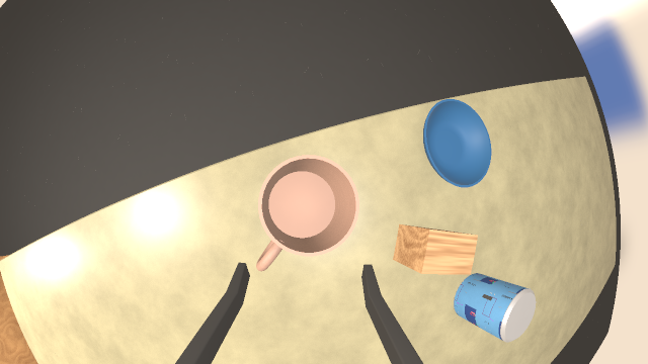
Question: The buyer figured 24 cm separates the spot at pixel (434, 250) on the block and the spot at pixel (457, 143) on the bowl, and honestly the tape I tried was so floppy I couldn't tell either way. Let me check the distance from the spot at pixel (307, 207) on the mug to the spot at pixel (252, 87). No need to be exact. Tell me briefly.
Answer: ~104 cm

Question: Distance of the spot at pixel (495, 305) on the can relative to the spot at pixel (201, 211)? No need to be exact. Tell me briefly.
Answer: My estimate is 38 cm.

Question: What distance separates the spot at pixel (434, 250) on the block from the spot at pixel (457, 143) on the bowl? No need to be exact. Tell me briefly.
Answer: It's about 18 cm.

